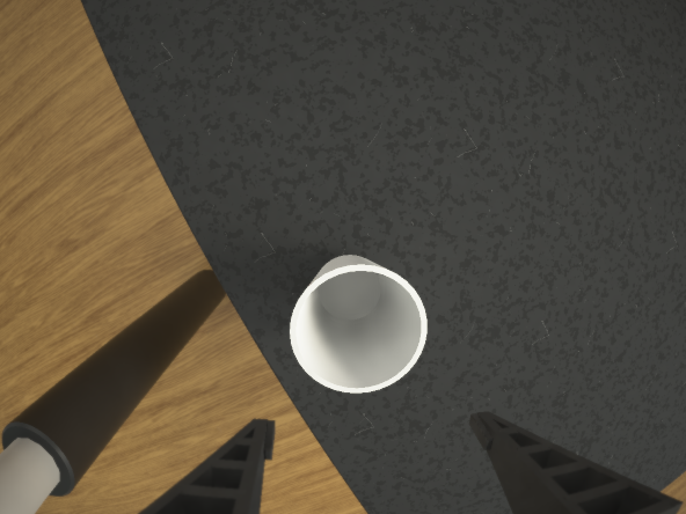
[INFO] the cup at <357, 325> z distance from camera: 27.5 cm
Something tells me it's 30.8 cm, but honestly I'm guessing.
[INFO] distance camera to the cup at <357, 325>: 27.5 cm
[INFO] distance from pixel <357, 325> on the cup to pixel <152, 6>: 27.1 cm
